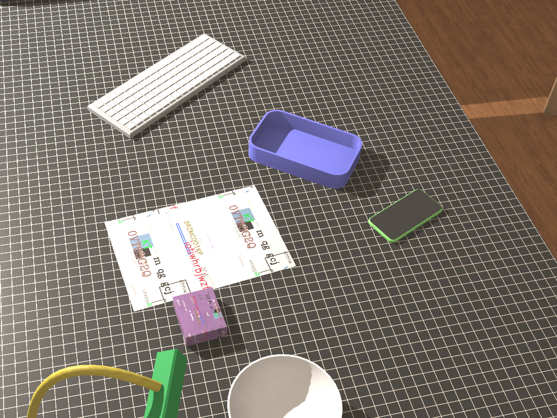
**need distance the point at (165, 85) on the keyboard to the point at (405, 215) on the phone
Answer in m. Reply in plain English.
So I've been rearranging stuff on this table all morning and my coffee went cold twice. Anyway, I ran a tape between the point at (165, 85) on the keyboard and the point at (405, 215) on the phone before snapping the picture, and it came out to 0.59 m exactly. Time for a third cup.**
That's given as 0.59 m.

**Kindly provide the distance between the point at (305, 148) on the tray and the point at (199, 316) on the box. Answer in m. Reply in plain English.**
I get 0.47 m.

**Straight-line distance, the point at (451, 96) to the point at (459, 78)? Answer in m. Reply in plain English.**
1.07 m

